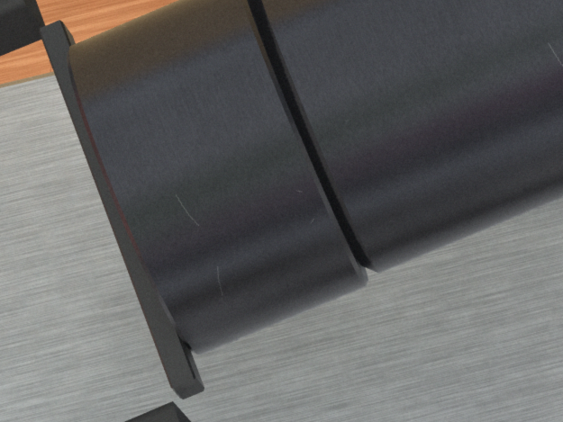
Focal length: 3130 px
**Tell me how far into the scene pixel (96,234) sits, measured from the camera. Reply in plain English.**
The range from the camera to pixel (96,234) is 83.2 cm.

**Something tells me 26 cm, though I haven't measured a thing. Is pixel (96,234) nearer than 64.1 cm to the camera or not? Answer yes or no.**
no

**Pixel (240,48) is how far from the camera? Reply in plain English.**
Pixel (240,48) sits 67.7 cm from the camera.

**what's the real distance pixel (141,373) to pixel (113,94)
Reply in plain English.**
A string stretched from pixel (141,373) to pixel (113,94) would measure 15.4 cm.

